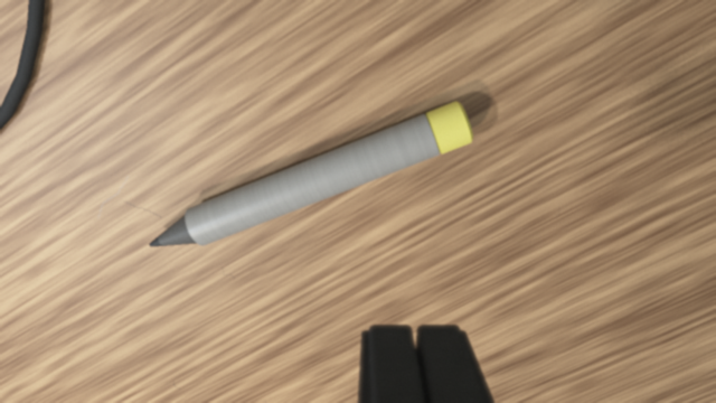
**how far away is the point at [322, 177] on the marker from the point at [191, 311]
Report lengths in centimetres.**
Just about 8.7 cm.

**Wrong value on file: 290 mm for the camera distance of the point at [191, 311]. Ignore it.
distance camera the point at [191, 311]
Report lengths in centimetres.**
I'd estimate 20.2 cm.

